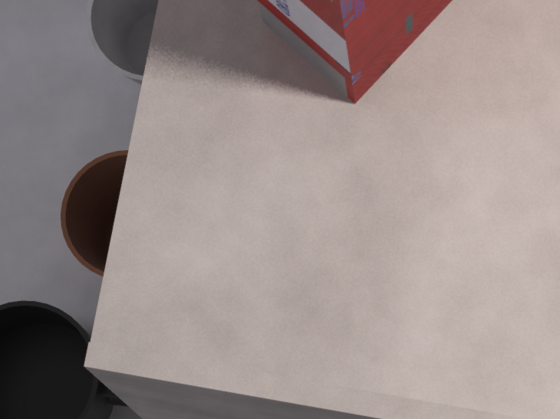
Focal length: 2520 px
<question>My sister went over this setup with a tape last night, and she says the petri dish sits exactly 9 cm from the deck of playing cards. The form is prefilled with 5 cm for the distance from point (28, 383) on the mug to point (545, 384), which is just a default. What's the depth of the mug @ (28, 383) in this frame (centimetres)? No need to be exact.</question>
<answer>160 cm</answer>
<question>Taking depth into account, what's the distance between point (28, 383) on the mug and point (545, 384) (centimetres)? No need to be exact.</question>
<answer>64 cm</answer>
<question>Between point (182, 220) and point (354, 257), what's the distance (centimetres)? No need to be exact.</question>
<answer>7 cm</answer>
